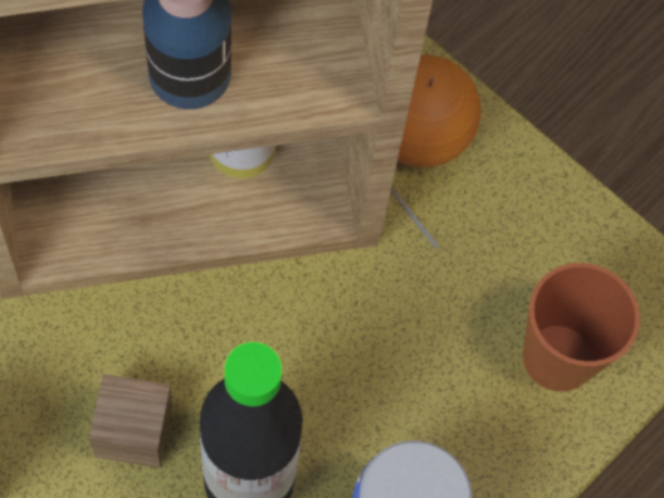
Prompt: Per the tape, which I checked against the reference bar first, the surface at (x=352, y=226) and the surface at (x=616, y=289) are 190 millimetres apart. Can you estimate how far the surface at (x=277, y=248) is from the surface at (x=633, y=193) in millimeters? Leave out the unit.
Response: 953

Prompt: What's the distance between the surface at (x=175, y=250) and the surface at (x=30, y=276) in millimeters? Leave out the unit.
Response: 102

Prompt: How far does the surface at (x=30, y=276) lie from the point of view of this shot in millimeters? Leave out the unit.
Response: 1062

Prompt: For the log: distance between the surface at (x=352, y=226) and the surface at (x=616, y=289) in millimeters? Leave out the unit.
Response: 190

